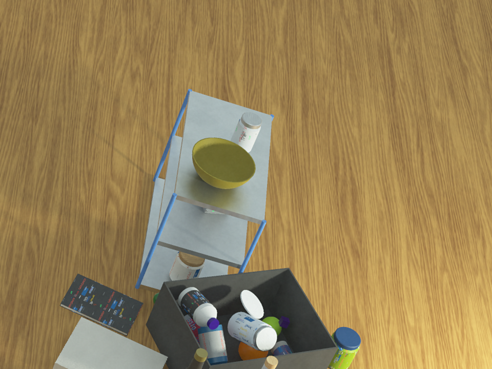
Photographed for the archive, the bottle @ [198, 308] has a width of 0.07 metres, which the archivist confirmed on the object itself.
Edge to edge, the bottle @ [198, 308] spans 0.07 metres.
